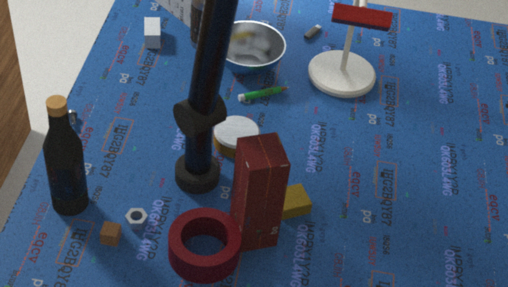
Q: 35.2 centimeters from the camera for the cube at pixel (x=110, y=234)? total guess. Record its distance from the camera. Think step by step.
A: Actual span ≈ 3.1 cm
Edge pixels: (101, 232), (120, 235)
Span in the image = √((120 − 101)² + (235 − 232)²) = 19 px
Focal length ≈ 750 px
Depth = focal length × actual span / span in the image = 750 × 3.1 / 19 = 122.4 cm
